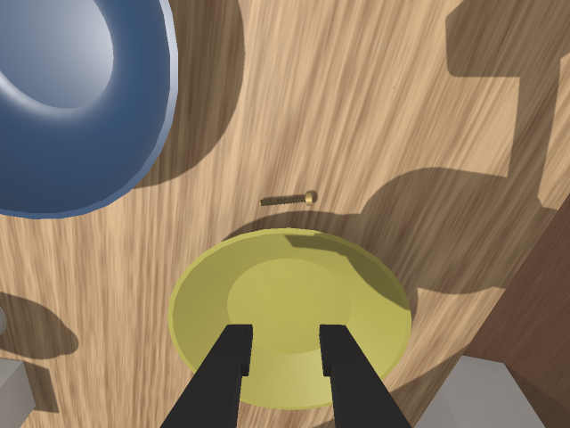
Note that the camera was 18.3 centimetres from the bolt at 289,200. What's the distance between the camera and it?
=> 18.3 centimetres
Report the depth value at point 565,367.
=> 141.7 centimetres
